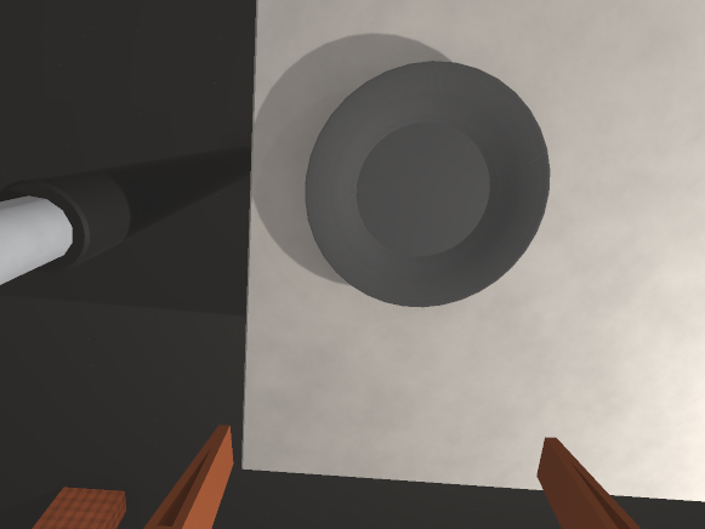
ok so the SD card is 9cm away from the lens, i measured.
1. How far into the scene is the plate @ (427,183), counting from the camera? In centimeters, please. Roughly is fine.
37
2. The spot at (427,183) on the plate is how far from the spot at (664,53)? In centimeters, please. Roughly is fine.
23
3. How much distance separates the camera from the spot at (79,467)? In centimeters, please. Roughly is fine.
146
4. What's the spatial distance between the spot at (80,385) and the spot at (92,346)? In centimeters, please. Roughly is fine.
17
